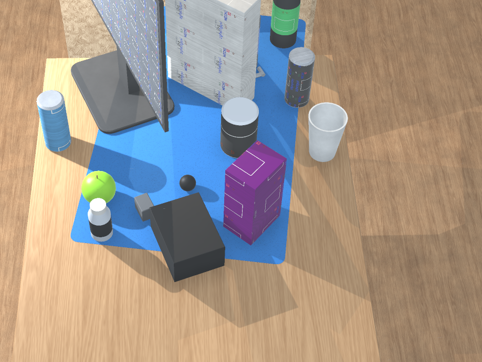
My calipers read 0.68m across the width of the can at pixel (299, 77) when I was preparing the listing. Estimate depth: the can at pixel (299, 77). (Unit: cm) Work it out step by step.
0.68m can't be right, so I'll go by the picture.
True size ≈ 5.2 cm
Edges: (286, 76), (311, 78)
Apparent size = √((311 - 286)² + (78 - 76)²) = 25 px
Focal length ≈ 910 px
Depth = focal length · true size / apparent size = 910 · 5.2 / 25 = 189.3 cm
